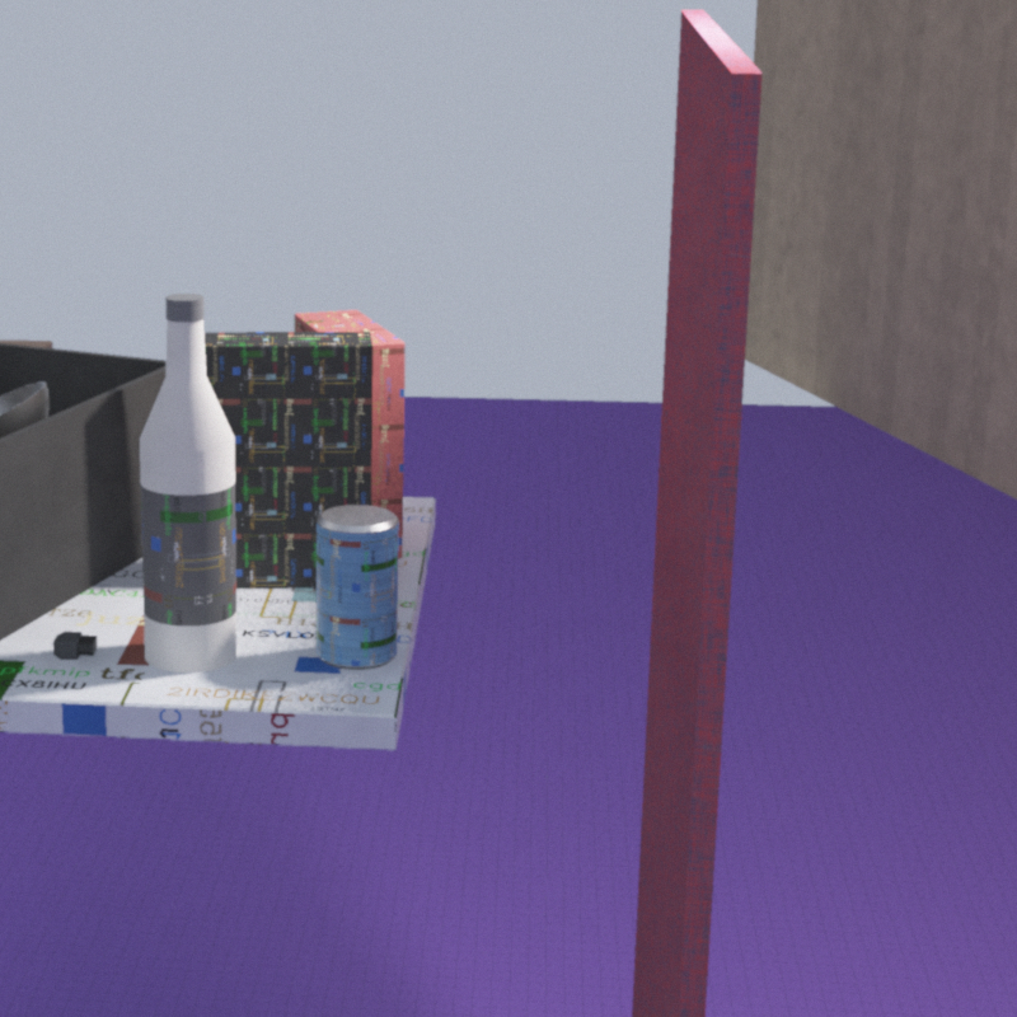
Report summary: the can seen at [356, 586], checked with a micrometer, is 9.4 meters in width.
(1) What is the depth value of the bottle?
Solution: 1.7 meters, roughly.
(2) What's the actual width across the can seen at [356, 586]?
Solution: It looks closer to 0.06 meters, so I'd double-check that 9.4 meters.
